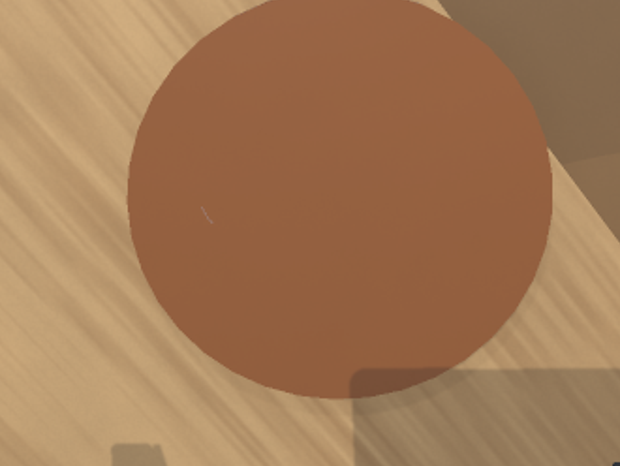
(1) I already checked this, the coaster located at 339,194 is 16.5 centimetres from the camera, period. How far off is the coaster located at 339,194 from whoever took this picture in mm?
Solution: 165
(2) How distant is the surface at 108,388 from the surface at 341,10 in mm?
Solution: 91
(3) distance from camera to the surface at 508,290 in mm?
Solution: 170
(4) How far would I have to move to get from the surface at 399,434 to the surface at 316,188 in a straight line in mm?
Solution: 57
